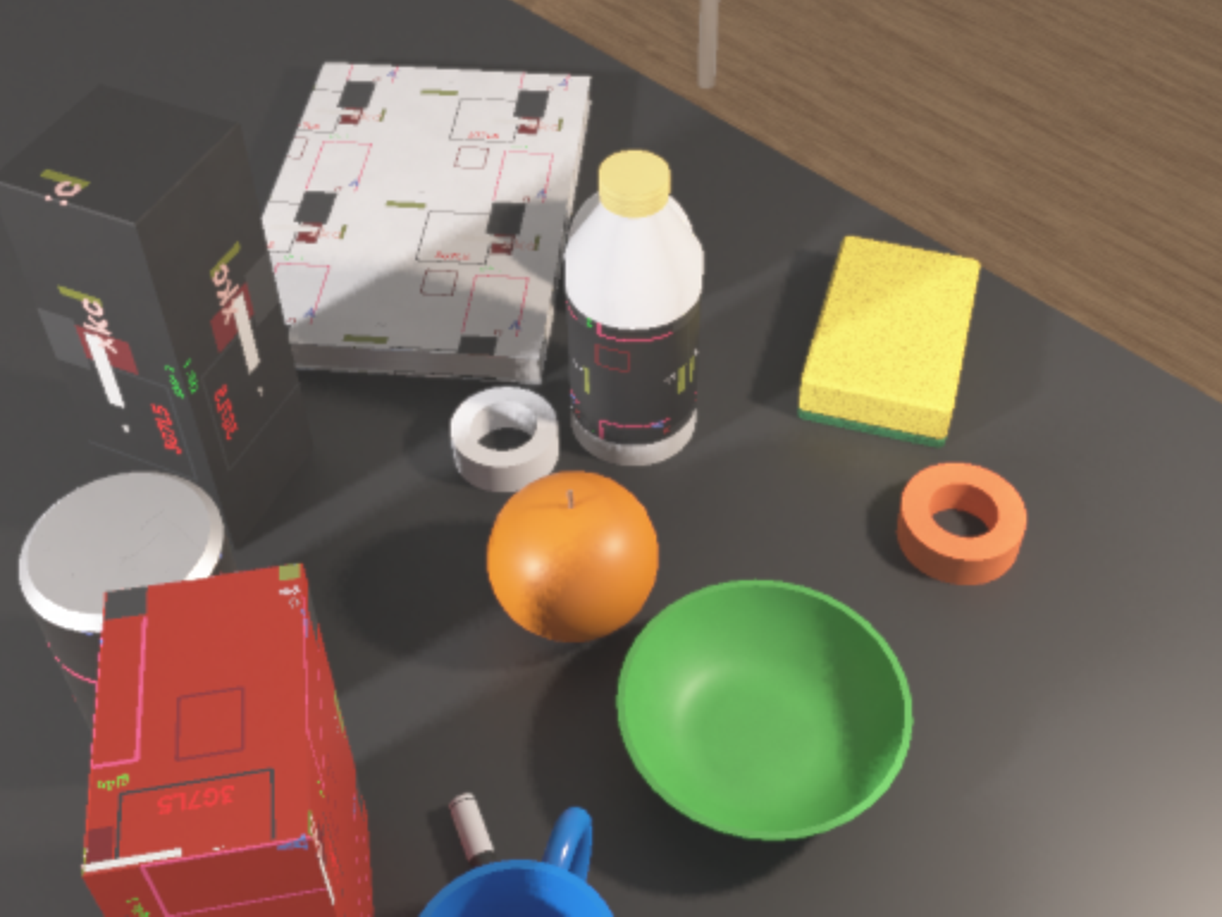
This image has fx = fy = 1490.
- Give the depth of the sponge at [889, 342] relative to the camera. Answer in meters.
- 0.747 meters.
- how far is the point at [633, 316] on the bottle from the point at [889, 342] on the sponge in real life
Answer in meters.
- 0.157 meters.
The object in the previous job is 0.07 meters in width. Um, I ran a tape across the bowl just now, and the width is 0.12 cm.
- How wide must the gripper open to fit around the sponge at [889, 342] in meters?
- 0.072 meters.
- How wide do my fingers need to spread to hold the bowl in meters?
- That 0.12 cm doesn't fit this picture. I'd estimate 0.117 meters.
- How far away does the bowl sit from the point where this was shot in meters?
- 0.627 meters.
